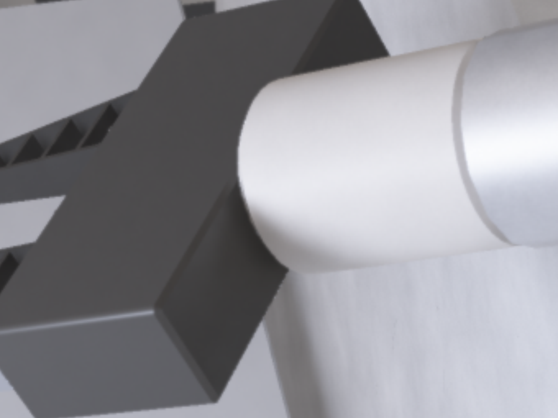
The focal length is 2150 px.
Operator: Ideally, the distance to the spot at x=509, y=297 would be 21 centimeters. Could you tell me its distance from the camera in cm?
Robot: Estimated at 71.9 centimeters.
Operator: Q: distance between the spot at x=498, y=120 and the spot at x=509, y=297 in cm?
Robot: Straight line: 25 centimeters.
